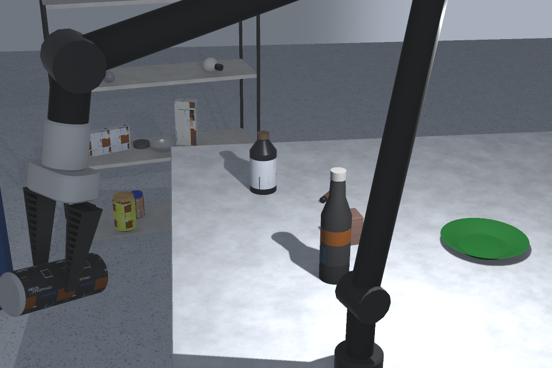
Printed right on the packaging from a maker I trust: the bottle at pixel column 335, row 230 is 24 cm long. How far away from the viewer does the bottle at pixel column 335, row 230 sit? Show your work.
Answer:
Actual size ≈ 24.0 cm (as stated)
Edge pixels: (333, 284), (338, 167)
Apparent size = sqrt((338 - 333)^2 + (284 - 167)^2) = 117 px
Focal length ≈ 760 px
Depth = focal length * actual size / apparent size = 760 * 24.0 / 117 = 155.9 cm
